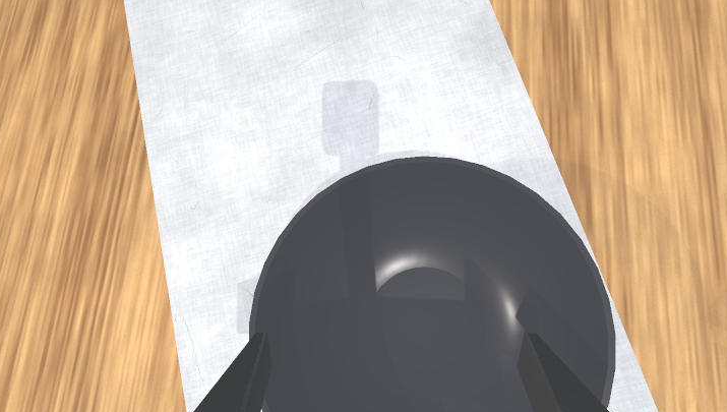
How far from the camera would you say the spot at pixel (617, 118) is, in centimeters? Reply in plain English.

Roughly 27.4 centimeters.

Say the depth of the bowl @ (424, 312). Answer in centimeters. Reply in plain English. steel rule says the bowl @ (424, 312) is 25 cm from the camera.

The camera is 25 centimeters from the bowl @ (424, 312).

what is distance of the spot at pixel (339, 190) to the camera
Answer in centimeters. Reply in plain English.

The depth is 22.4 centimeters.

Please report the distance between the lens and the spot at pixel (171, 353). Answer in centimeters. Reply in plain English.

26.9 centimeters from the camera.

